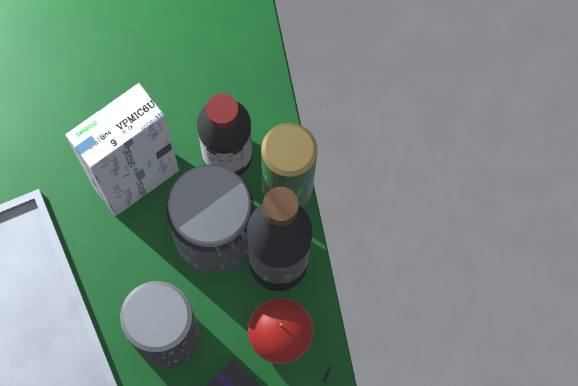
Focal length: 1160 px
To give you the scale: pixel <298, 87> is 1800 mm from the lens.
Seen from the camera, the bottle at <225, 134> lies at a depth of 1041 mm.
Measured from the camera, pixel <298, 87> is 1800 mm away.
